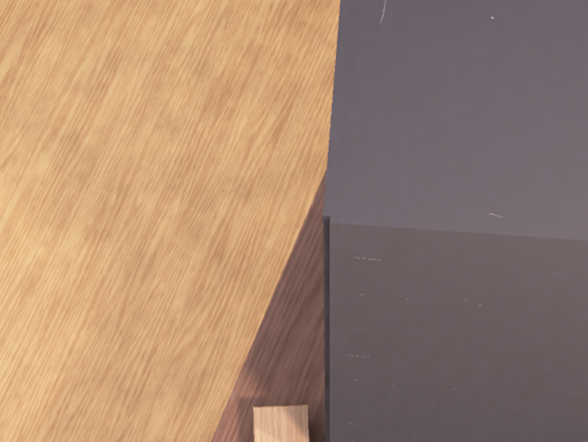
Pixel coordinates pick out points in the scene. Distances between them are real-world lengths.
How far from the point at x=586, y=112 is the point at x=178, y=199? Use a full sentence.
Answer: The distance from the point at x=178, y=199 to the point at x=586, y=112 is 1415 mm.
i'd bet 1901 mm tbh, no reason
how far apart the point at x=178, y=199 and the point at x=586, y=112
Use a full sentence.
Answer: The 3D distance between the point at x=178, y=199 and the point at x=586, y=112 comes to 1415 mm.
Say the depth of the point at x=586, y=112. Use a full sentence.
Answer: The camera sees the point at x=586, y=112 at a depth of 720 mm.
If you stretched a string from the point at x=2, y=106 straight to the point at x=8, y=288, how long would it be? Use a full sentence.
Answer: In the real scene, the point at x=2, y=106 and the point at x=8, y=288 are separated by 296 mm, point to point.
